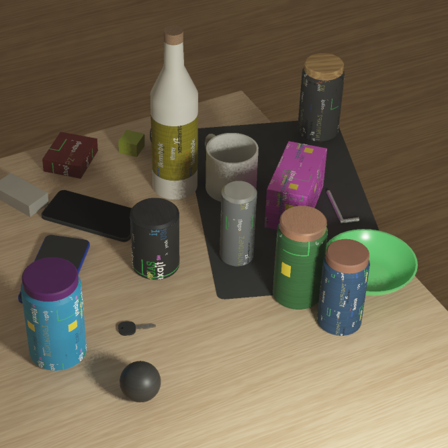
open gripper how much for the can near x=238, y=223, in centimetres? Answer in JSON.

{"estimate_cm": 5}

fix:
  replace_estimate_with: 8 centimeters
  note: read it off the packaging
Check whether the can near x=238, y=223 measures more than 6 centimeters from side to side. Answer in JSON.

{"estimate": true}

